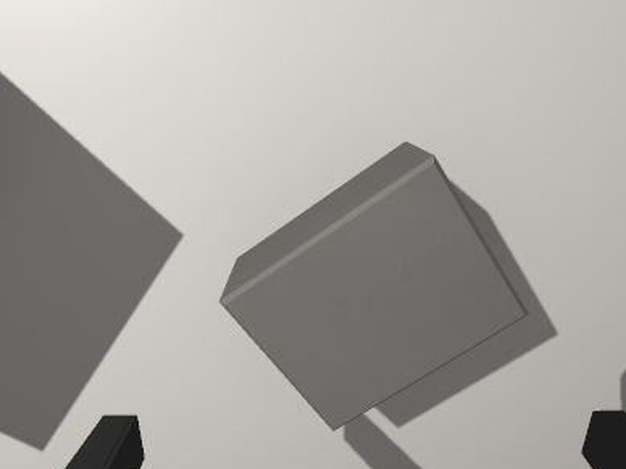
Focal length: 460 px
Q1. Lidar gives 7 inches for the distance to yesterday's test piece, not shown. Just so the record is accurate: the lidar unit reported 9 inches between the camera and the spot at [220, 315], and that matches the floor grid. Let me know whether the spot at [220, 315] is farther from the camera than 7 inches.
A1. Yes.

